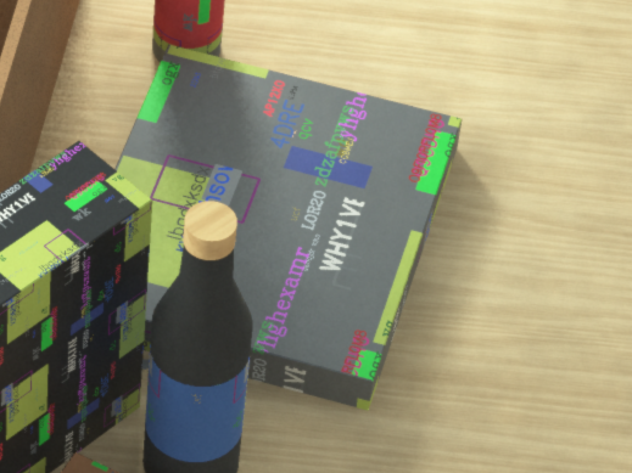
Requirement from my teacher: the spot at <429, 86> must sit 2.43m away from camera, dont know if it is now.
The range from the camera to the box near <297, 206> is 2.14m.
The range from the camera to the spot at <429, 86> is 2.26m.
